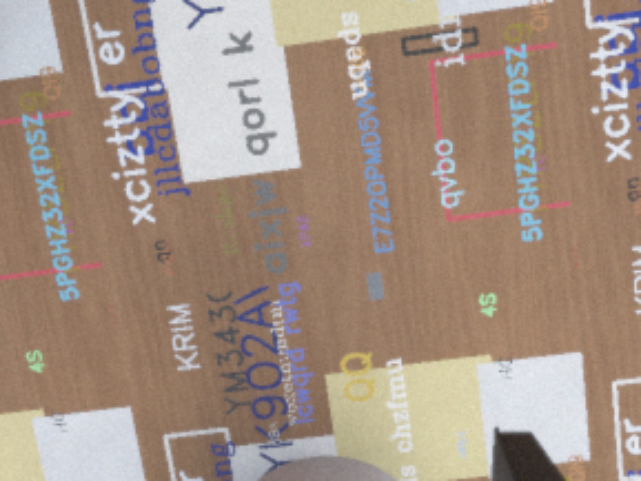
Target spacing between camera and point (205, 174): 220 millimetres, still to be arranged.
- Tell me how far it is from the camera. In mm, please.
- 300 millimetres
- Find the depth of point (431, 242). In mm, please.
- 304 millimetres
